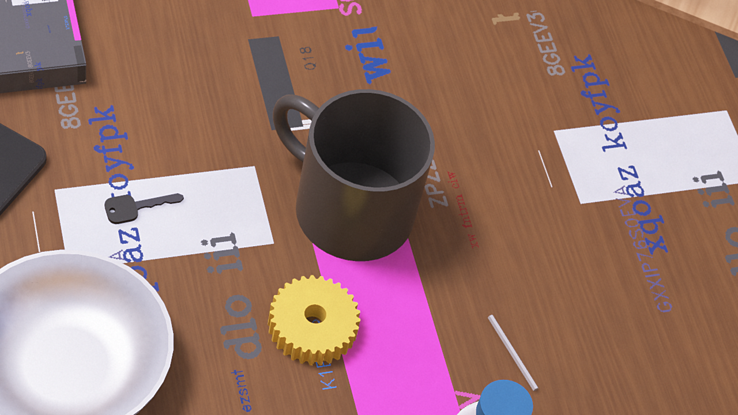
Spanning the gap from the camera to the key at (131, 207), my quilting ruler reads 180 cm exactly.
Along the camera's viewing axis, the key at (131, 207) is 180 cm out.
